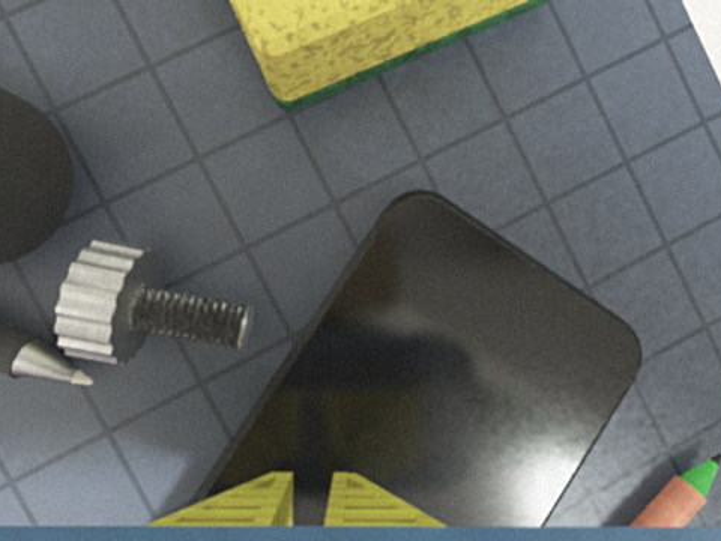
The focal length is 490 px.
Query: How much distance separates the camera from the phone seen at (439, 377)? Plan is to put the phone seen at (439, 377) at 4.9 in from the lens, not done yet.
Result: 4.3 in
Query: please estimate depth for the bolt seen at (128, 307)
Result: 3.8 in
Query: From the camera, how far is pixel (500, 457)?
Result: 4.3 in
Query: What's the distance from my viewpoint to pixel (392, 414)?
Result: 4.3 in
